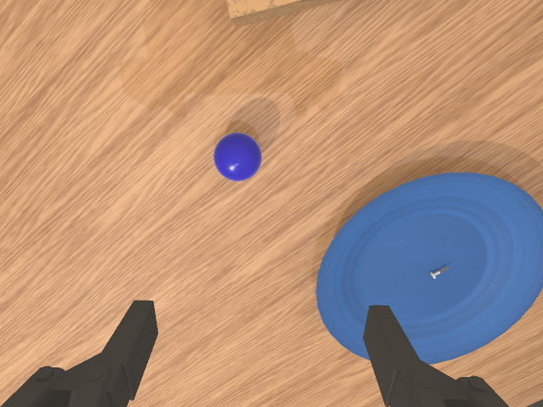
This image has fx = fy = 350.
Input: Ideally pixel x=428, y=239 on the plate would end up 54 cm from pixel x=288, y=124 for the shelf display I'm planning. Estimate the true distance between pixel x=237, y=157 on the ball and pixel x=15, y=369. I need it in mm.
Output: Between pixel x=237, y=157 on the ball and pixel x=15, y=369, the distance is 382mm.
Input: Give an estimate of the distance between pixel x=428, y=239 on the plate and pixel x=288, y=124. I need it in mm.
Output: Taking depth into account, pixel x=428, y=239 on the plate and pixel x=288, y=124 are 181mm apart.
